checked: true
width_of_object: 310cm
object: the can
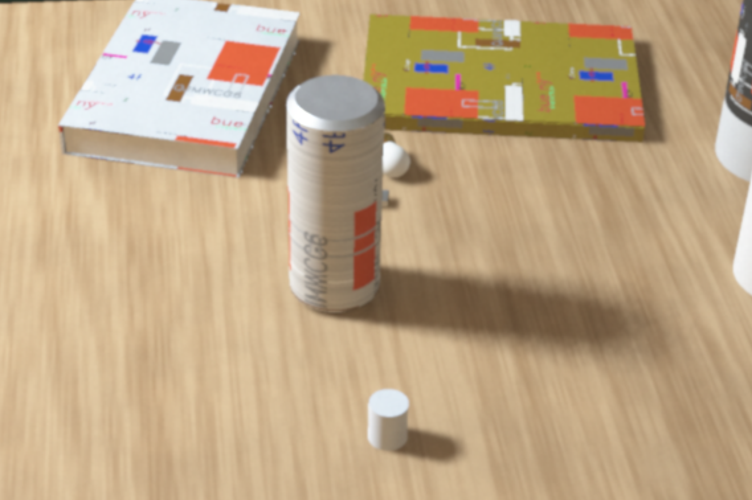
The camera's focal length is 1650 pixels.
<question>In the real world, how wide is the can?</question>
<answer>Roughly 5.1cm. The 310cm figure must have the wrong number or unit.</answer>
